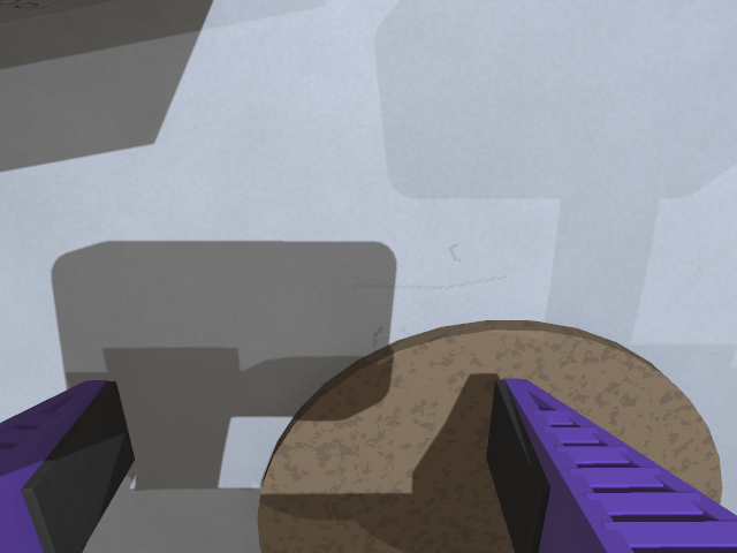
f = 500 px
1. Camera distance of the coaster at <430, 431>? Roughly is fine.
4 inches.
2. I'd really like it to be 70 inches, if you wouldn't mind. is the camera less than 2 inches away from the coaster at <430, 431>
Nope.
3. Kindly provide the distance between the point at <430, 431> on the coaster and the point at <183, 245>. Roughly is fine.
2 inches.
